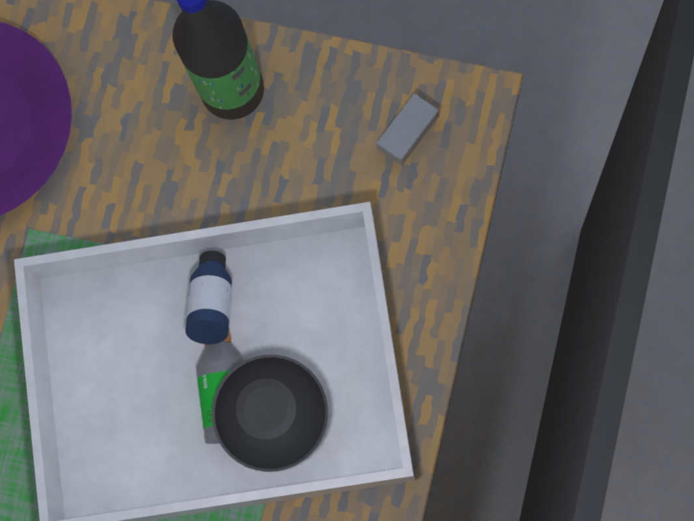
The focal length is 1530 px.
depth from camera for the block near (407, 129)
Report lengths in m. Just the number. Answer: 1.74
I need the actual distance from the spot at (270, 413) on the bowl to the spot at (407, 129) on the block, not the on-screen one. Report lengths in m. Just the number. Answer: 0.36
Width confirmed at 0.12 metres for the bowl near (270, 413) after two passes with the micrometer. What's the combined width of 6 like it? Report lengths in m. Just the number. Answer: 0.72
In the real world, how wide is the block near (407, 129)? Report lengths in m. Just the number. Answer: 0.04
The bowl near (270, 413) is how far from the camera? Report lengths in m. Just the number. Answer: 1.6
